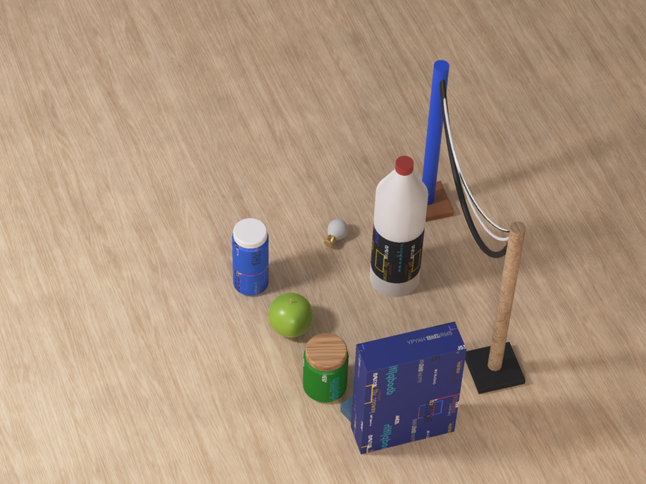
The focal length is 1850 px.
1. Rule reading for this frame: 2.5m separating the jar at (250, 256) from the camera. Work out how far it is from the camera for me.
2.5m
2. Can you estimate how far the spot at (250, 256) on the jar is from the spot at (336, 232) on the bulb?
around 0.17m
